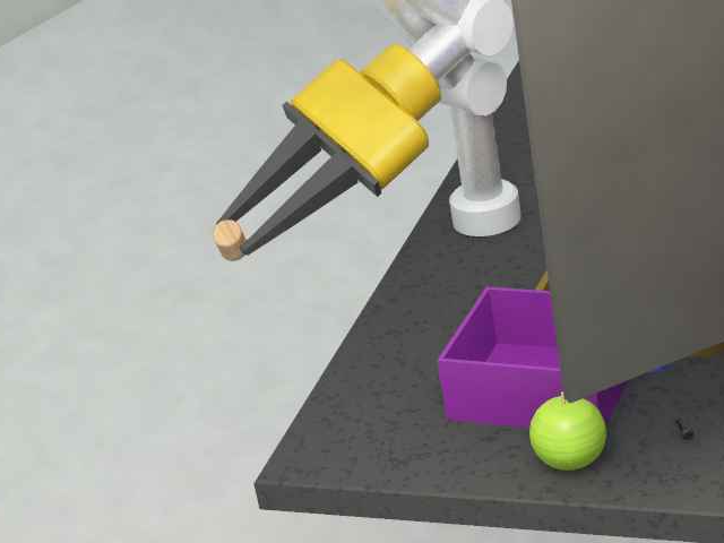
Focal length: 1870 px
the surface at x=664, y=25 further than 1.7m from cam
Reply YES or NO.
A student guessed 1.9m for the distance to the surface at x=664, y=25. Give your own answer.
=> NO
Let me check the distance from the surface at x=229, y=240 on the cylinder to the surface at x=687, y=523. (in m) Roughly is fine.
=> 0.5m
